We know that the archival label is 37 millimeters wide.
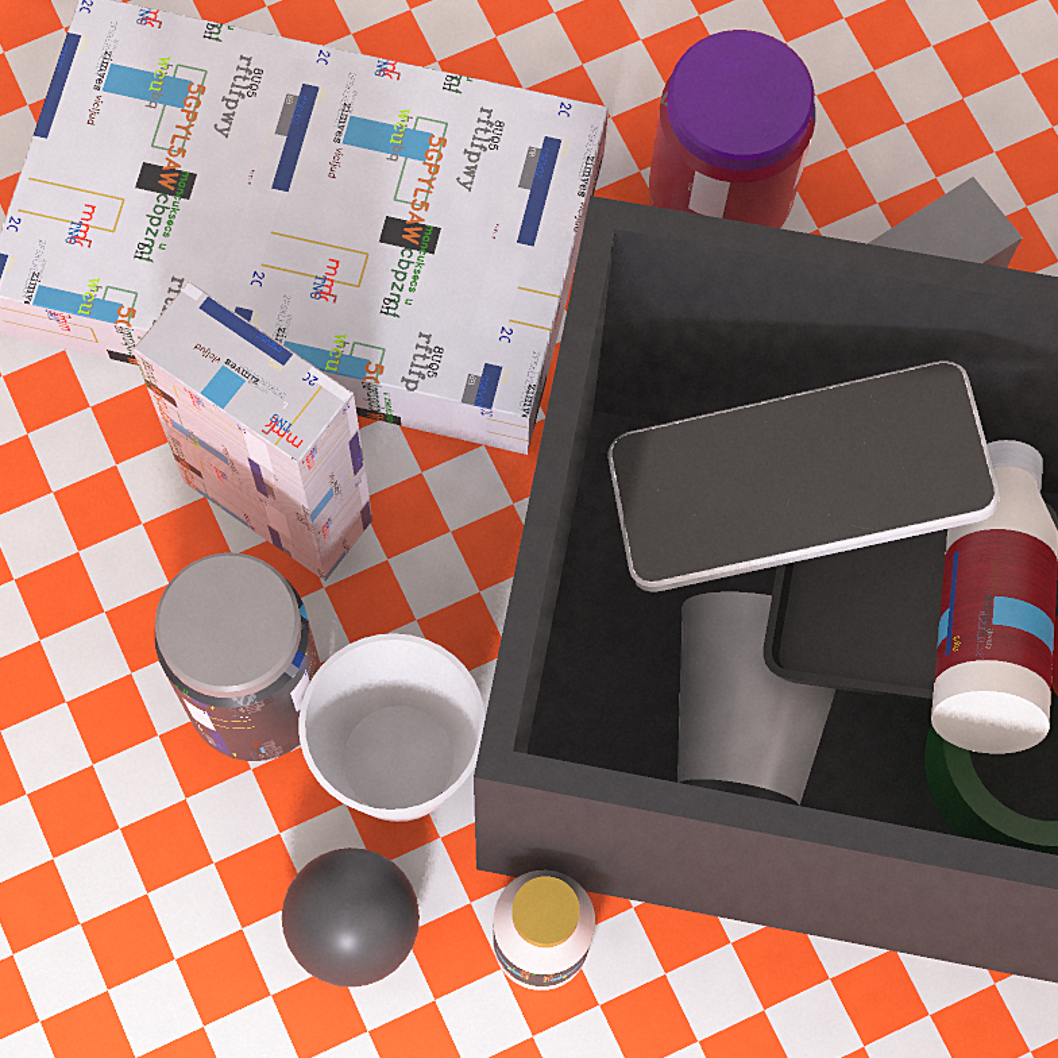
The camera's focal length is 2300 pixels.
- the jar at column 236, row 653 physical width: 67 millimeters.
